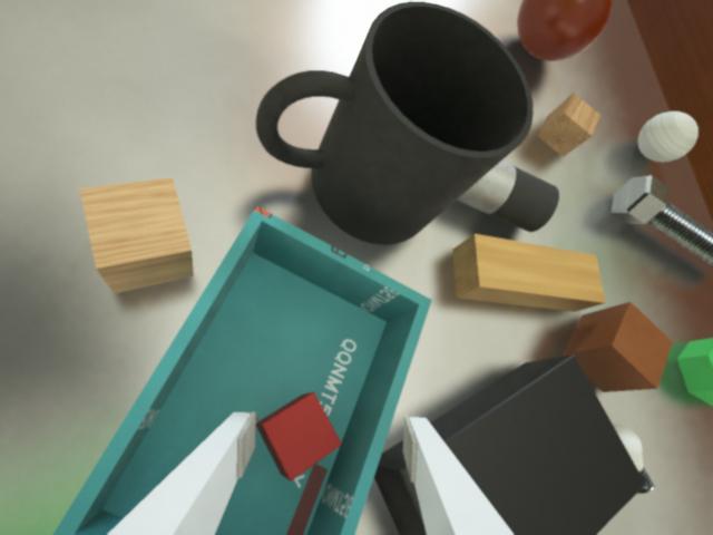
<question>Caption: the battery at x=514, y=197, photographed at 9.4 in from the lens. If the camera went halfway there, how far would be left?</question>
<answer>4.7 in</answer>
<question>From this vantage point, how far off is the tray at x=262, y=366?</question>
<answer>7.3 in</answer>
